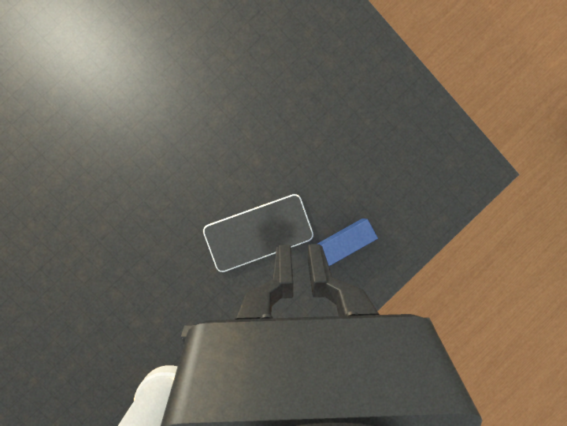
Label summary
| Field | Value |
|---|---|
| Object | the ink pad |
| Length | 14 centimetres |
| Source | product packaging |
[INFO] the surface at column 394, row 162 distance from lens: 43 centimetres
